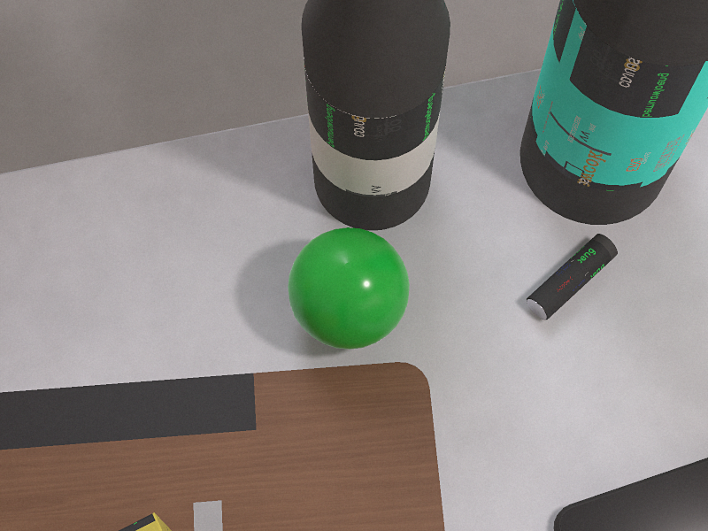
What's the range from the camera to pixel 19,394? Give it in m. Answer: 0.55m
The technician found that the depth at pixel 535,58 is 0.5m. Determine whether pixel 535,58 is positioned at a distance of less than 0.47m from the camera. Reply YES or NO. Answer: NO
